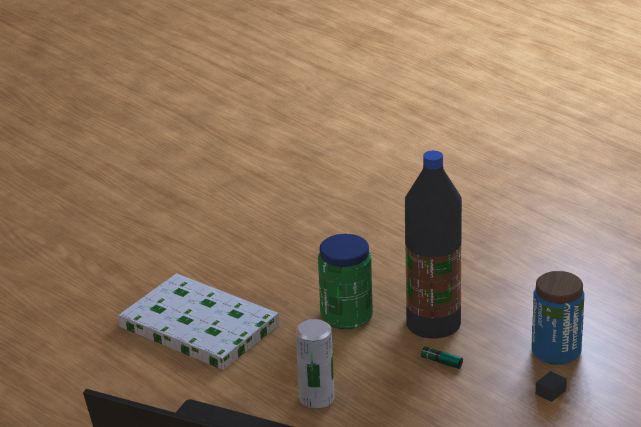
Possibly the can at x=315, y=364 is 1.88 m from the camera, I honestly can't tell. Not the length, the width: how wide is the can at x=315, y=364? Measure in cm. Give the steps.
Depth ≈ 250.6 cm
Edge pixels: (297, 364), (332, 363)
Span in the image = sqrt((332 - 297)^2 + (364 - 363)^2) = 35 px
Focal length ≈ 1690 px
Physical span = depth * span in the image / focal length = 250.6 * 35 / 1690 = 5.2 cm
